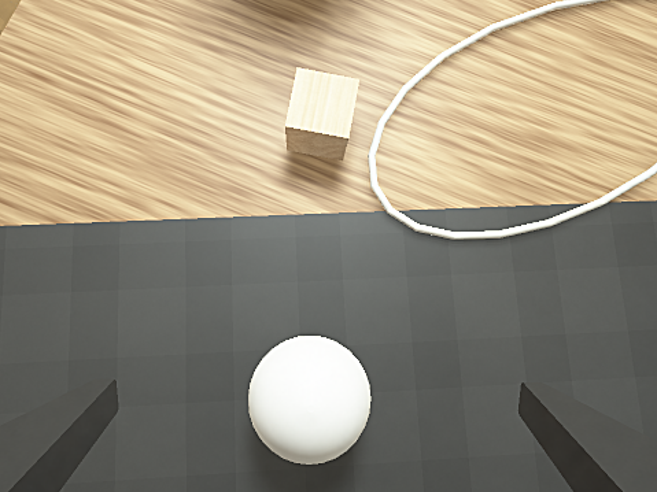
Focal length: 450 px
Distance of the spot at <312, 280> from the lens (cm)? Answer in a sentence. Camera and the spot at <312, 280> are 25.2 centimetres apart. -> The camera is separated from the spot at <312, 280> by 25.2 centimetres.
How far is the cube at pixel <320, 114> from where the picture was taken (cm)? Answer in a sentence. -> The z-distance from the camera to the cube at pixel <320, 114> is 23.4 centimetres.
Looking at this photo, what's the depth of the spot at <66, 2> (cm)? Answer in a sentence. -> Along the camera's viewing axis, the spot at <66, 2> is 27.1 centimetres out.
